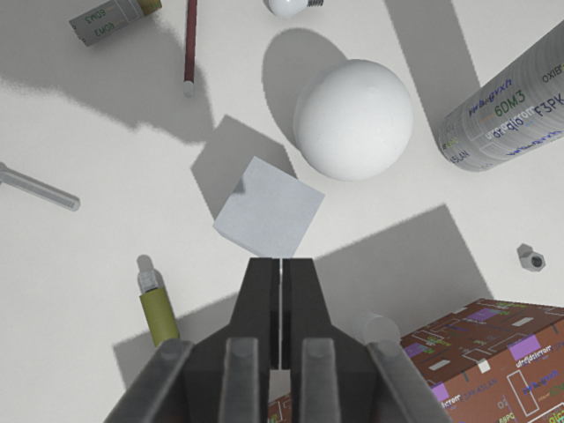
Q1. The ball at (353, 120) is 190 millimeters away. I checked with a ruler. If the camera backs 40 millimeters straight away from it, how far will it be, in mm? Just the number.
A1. 230

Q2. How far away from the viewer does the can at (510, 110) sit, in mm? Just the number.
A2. 203

